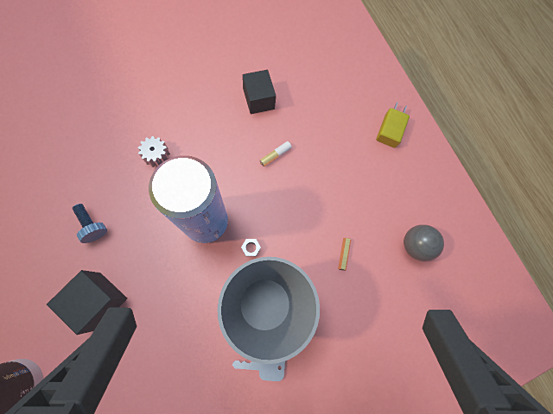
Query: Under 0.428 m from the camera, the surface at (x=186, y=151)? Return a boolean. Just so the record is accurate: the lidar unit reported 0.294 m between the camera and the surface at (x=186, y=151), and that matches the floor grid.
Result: True
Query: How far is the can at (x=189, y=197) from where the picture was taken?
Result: Roughly 0.182 m
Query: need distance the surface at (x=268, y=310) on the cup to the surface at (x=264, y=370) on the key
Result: Roughly 0.045 m
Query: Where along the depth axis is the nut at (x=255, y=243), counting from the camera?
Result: Roughly 0.269 m
